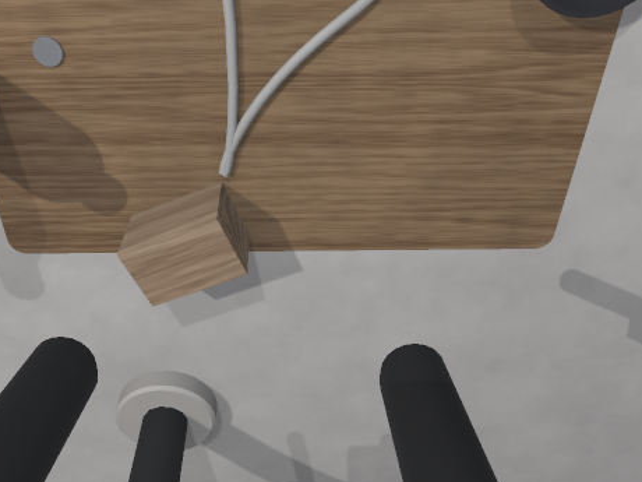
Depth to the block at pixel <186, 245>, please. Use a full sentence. The distance from the camera to the block at pixel <186, 245> is 384 mm.
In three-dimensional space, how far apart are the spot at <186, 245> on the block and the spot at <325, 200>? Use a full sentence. A string stretched from the spot at <186, 245> on the block to the spot at <325, 200> would measure 108 mm.
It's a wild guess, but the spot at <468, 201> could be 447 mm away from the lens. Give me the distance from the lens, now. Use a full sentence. In camera coordinates, the spot at <468, 201> has a depth of 440 mm.
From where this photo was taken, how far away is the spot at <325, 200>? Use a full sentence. The spot at <325, 200> sits 430 mm from the camera.
